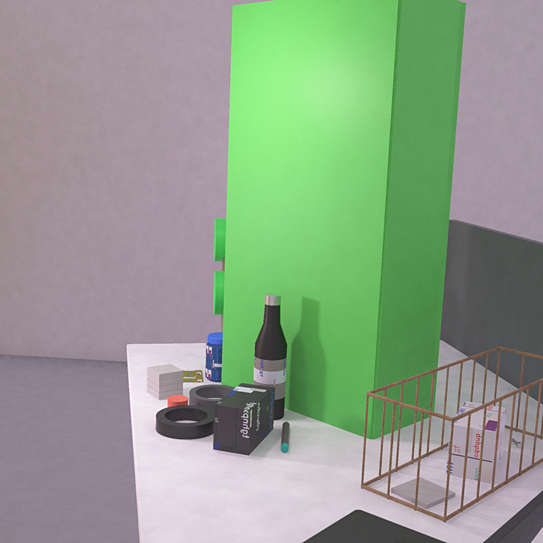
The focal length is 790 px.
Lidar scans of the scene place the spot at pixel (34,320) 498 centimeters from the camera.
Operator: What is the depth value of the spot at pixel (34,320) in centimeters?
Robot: 498 centimeters
